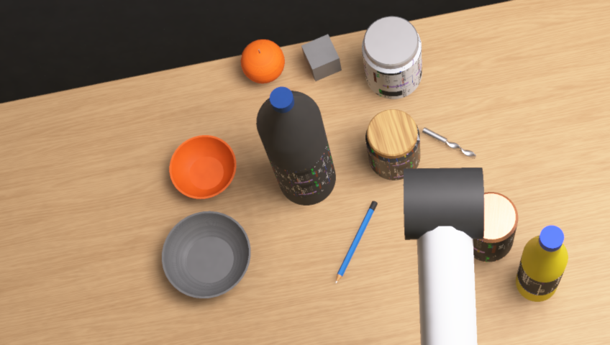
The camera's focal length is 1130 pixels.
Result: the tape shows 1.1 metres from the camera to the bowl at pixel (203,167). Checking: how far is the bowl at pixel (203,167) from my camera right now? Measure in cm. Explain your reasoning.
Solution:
Depth ≈ 110.0 cm (as stated)
Answer: 110.0 cm
